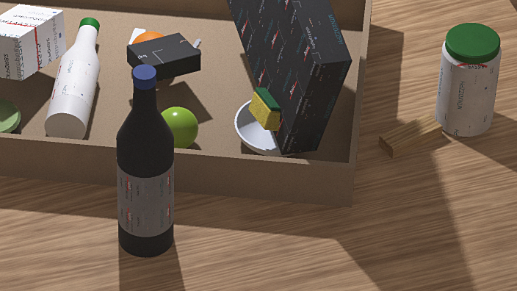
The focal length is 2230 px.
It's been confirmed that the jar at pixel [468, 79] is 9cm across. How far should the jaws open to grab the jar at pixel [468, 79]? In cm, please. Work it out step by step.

Actual span ≈ 9.0 cm (your figure)
Answer: 9.0 cm
